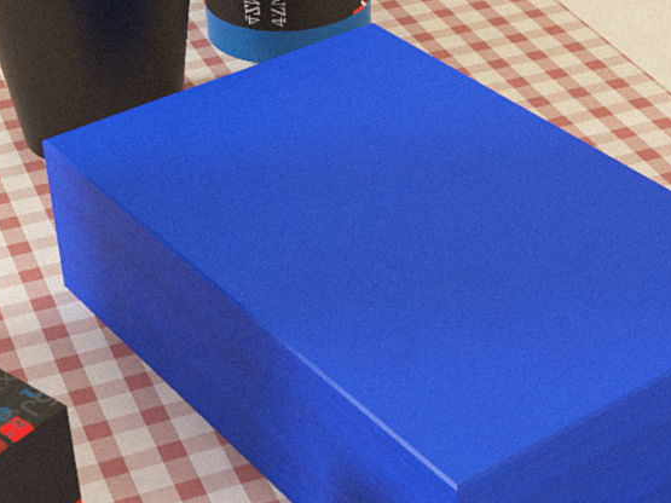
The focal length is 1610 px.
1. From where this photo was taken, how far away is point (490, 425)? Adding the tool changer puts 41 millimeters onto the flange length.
About 375 millimeters
